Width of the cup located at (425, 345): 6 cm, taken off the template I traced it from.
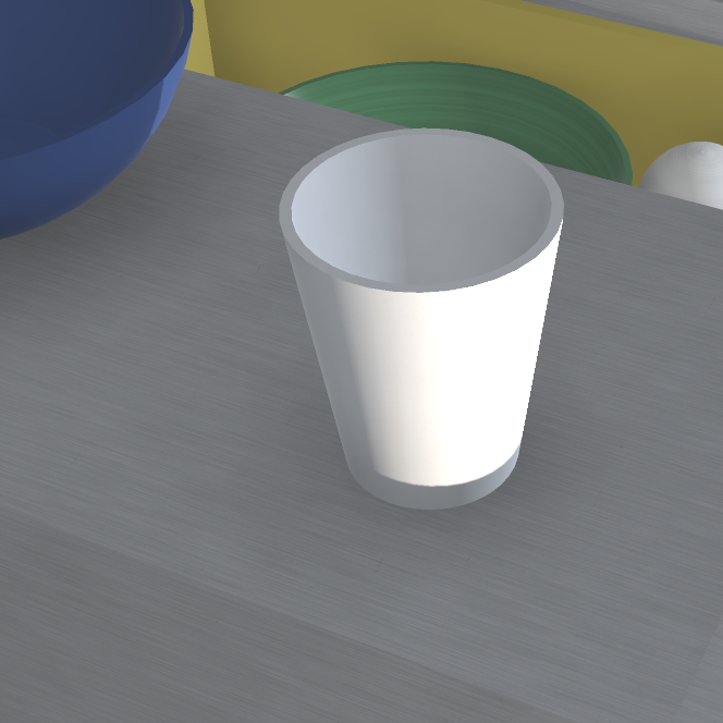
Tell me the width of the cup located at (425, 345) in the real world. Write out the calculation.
True size: about 6.0 cm (as stated)
Answer: 6.0 cm
